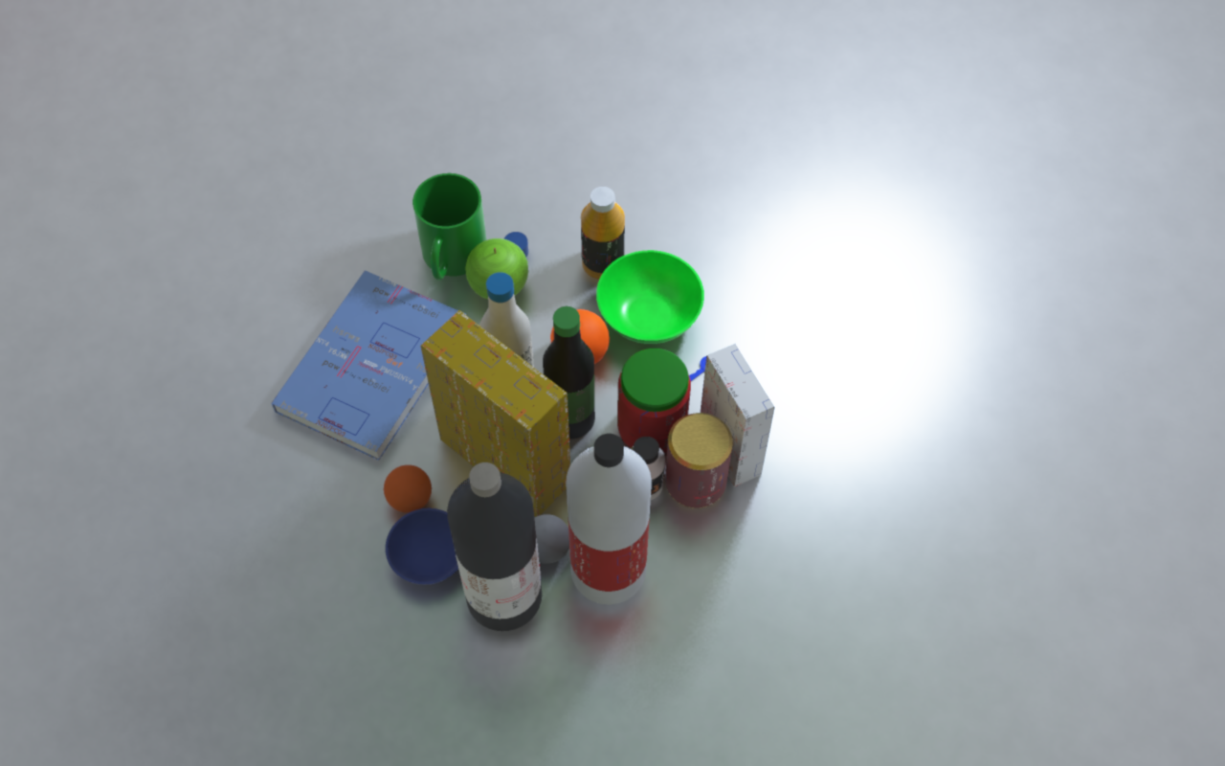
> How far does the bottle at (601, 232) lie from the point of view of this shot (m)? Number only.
1.83
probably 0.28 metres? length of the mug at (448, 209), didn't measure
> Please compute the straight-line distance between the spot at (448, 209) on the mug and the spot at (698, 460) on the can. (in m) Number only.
0.52
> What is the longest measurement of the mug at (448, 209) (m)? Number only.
0.13
